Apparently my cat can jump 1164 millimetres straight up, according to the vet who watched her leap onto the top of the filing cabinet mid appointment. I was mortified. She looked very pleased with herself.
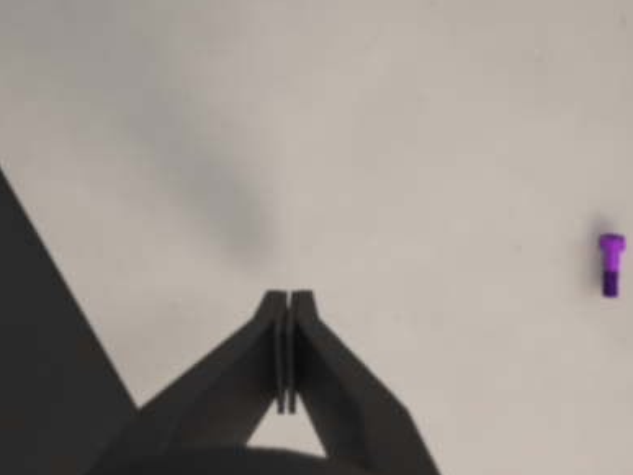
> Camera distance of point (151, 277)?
It's 185 millimetres away.
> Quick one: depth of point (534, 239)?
177 millimetres or so.
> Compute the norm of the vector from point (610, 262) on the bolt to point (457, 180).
~58 millimetres
